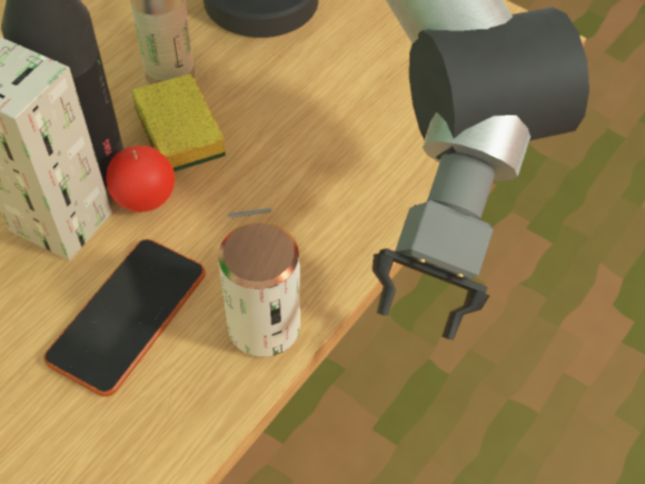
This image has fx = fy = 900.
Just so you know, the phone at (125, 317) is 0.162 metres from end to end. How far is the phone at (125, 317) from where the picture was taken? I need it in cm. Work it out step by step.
True span = 16.2 cm (given)
Edge pixels: (73, 381), (174, 251)
Span in the image = √((174 − 73)² + (381 − 251)²) = 165 px
Distance from the camera = focal length × true span ÷ span in the image = 900 × 16.2 ÷ 165 = 88.4 cm
